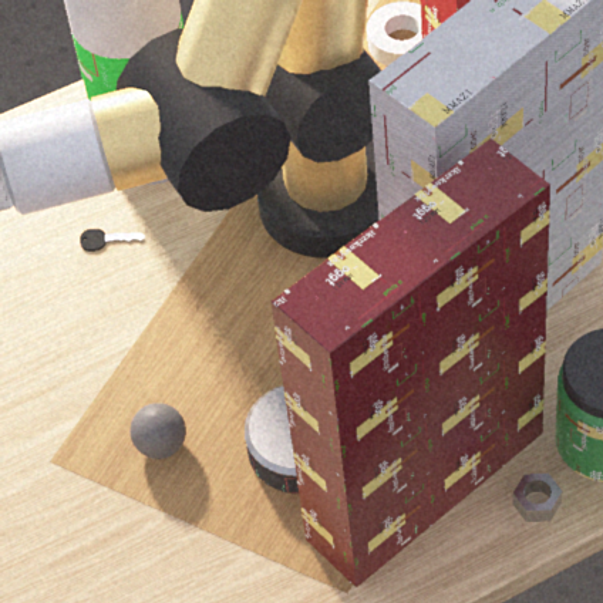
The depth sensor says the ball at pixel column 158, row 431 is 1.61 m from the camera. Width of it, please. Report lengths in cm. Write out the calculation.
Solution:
Depth = 161.0 cm, as given
Edges: (130, 430), (185, 430)
Size in the image = 185 - 130 = 55 px
Focal length ≈ 2120 px
Actual size = depth * size in the image / focal length = 161.0 * 55 / 2120 = 4.2 cm
